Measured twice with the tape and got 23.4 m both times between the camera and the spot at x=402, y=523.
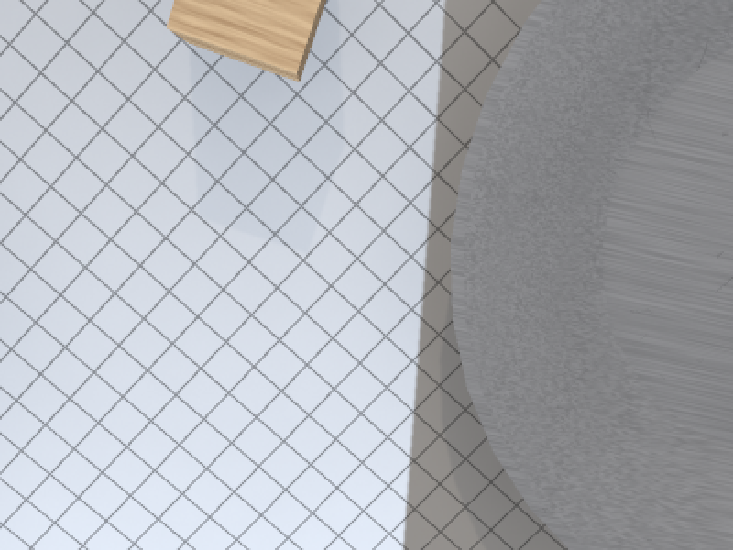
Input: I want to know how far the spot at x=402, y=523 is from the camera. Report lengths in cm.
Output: That 23.4 m doesn't fit this picture. I'd estimate 23.4 centimetres.
